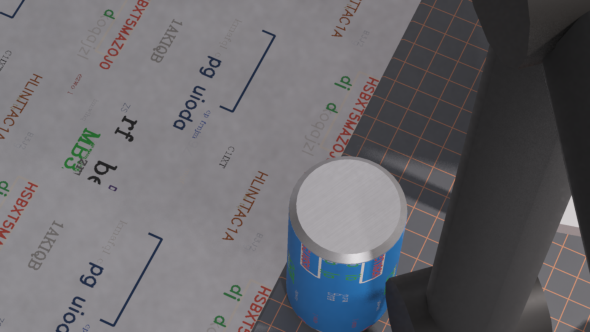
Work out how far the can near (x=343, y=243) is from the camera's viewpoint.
87.3 cm.

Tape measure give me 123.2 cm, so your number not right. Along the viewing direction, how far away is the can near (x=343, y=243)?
123.2 cm.

